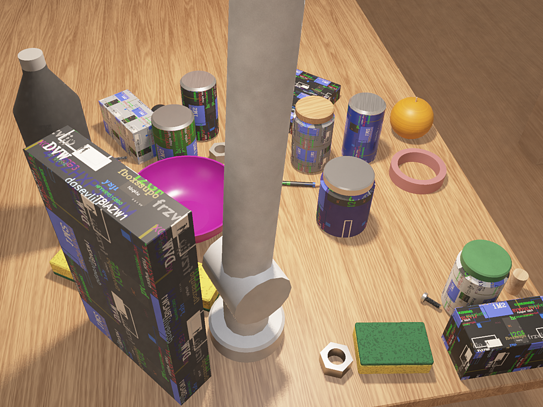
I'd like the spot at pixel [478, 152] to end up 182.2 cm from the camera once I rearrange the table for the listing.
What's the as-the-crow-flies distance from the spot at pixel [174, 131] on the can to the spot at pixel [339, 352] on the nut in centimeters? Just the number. 44.8
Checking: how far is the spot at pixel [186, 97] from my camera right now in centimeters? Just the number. 99.5
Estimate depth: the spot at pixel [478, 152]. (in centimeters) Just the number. 224.7
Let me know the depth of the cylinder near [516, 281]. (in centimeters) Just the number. 80.7
